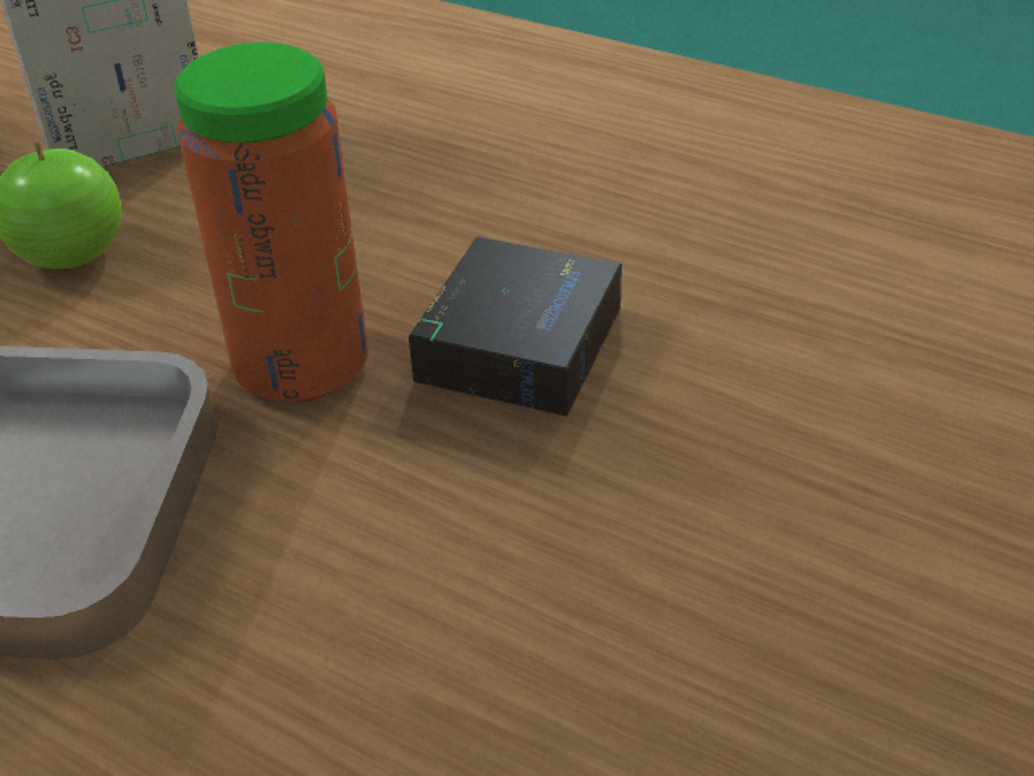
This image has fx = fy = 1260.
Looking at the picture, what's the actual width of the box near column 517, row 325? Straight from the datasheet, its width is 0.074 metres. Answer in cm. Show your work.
True span = 7.4 cm, as given
Answer: 7.4 cm
